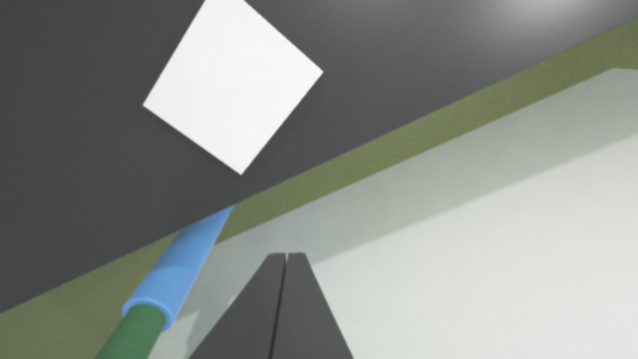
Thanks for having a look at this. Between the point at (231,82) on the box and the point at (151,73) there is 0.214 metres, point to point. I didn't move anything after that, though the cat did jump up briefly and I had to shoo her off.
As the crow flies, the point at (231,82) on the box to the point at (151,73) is 0.214 metres.
